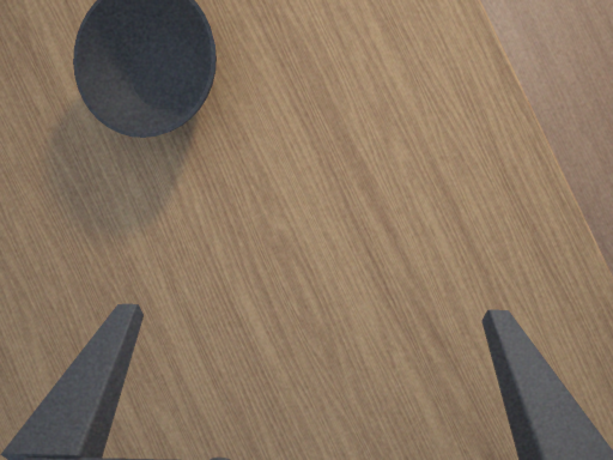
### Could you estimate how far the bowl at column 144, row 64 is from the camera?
about 36.9 centimeters

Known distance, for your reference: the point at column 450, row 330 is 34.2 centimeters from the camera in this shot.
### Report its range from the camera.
34.2 centimeters

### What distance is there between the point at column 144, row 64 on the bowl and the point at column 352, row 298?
about 25.9 centimeters

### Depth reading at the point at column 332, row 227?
about 35.3 centimeters

